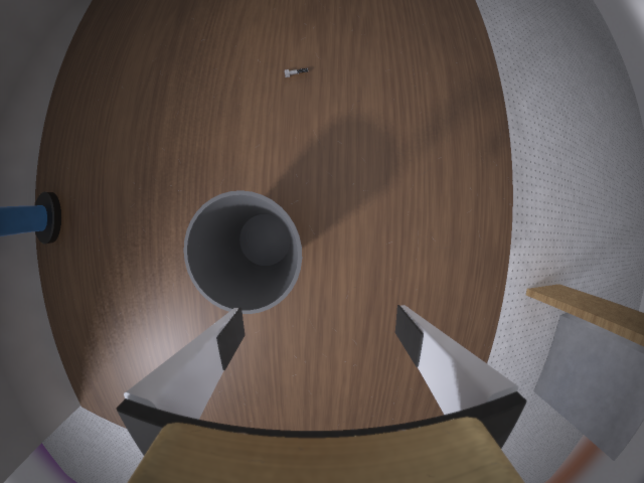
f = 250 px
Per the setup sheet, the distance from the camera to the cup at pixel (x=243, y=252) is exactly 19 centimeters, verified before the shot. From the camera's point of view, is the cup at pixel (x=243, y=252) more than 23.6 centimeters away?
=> No.
